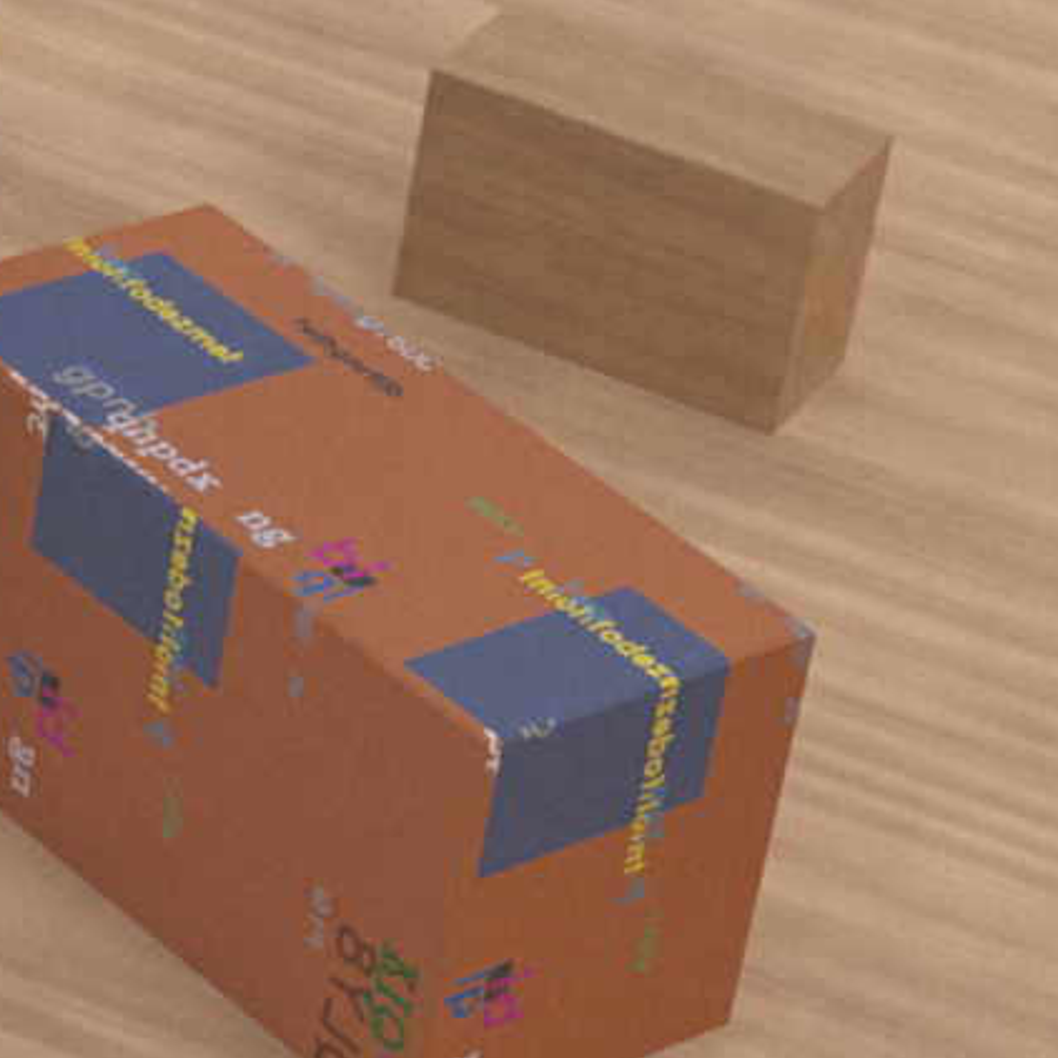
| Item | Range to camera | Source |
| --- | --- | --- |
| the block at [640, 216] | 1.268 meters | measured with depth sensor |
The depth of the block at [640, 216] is 1.268 meters.
